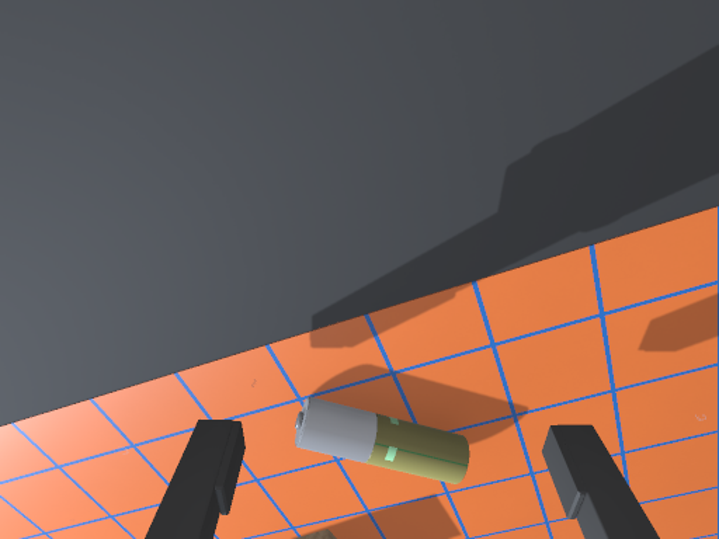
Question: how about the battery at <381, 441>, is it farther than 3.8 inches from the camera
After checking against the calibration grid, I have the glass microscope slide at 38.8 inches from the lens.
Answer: Yes.

